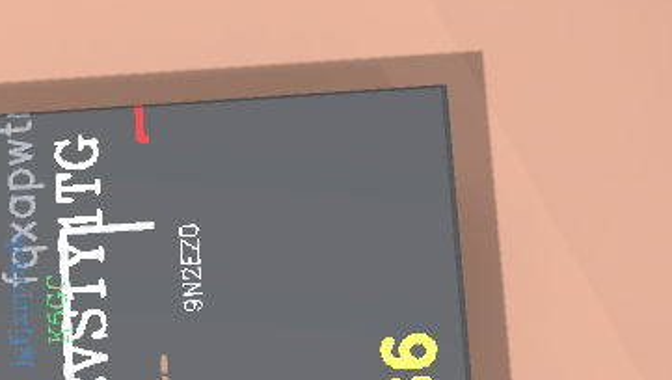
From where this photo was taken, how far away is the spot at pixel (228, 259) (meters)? About 0.553 meters.
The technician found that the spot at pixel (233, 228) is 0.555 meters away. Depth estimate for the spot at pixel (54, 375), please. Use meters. About 0.547 meters.
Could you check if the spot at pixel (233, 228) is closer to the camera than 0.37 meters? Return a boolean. False
